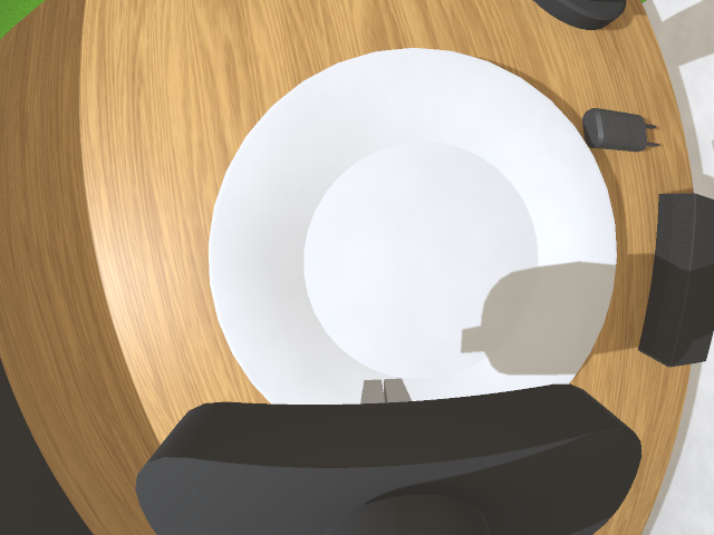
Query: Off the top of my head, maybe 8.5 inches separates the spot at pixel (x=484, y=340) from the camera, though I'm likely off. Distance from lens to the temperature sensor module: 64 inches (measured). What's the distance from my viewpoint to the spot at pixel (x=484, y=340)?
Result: about 7.7 inches
